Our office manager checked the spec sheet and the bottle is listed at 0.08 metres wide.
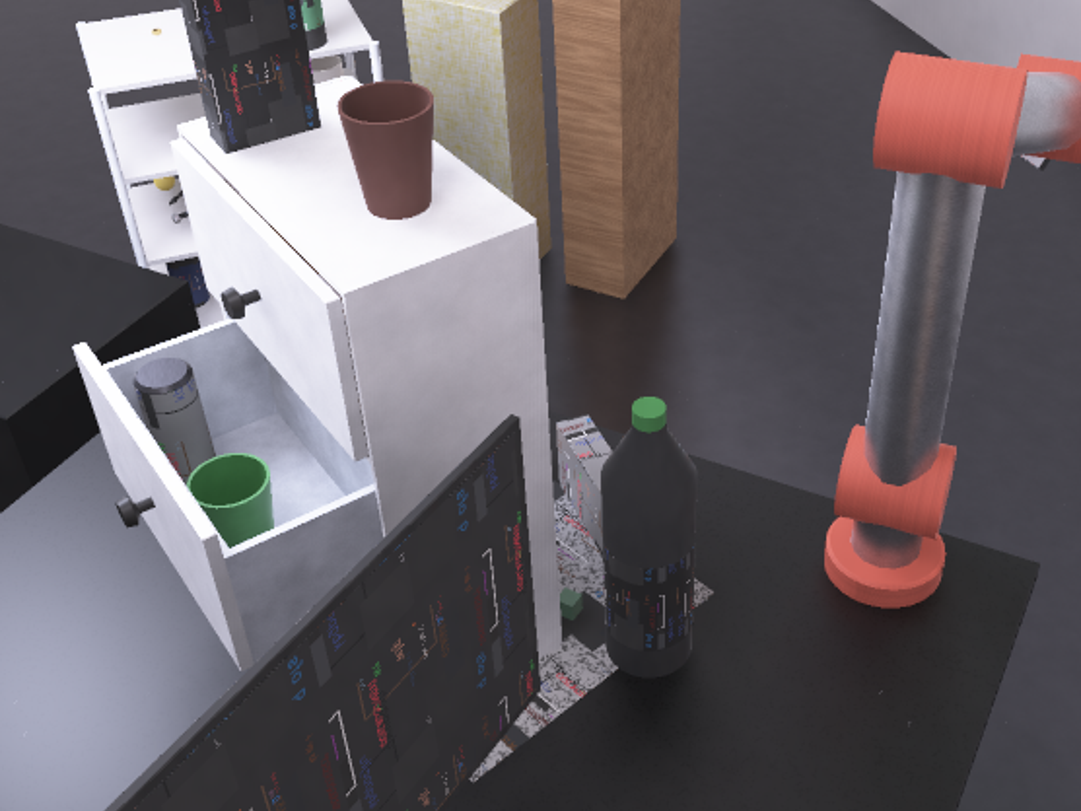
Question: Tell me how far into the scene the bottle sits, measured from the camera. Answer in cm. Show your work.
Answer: True size ≈ 8.0 cm (your figure)
Edge pixels: (603, 537), (695, 537)
Apparent size = 695 - 603 = 92 px
Focal length ≈ 1340 px
Depth = focal length · true size / apparent size = 1340 · 8.0 / 92 = 116.5 cm
